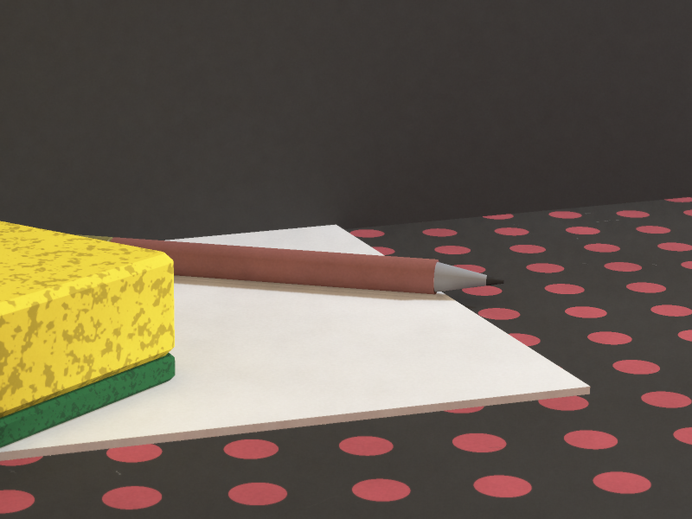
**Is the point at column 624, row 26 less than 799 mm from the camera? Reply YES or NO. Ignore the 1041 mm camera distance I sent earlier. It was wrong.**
YES

